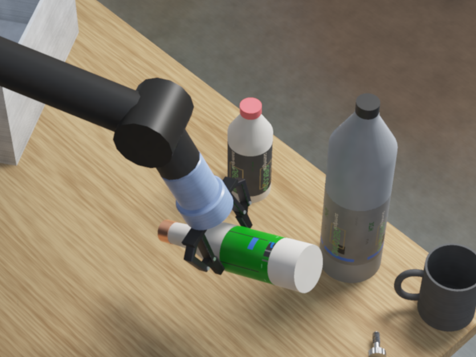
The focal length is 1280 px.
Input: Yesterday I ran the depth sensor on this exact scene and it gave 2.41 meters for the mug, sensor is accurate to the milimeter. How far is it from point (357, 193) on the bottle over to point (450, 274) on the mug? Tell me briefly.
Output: I get 0.29 meters.
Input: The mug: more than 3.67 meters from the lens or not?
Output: No
